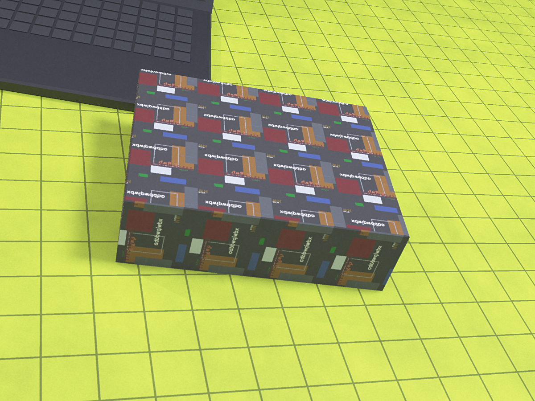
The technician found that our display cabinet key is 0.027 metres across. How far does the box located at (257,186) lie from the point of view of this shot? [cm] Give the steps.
Real size ≈ 19.4 cm
Edge pixels: (127, 165), (396, 197)
Apparent size = √((396 − 127)² + (197 − 165)²) = 271 px
Focal length ≈ 700 px
Depth = focal length × real size ÷ apparent size = 700 × 19.4 ÷ 271 = 50.1 cm
